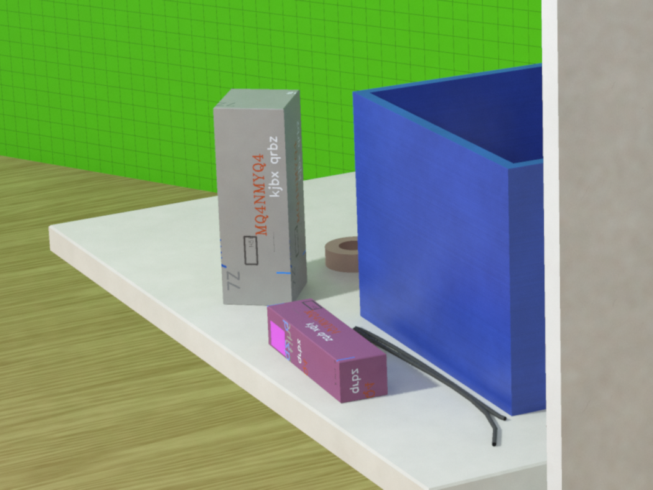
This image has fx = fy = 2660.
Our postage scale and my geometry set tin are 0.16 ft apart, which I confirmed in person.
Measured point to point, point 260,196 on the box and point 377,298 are 0.5 ft apart.
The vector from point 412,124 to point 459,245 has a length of 0.4 ft.
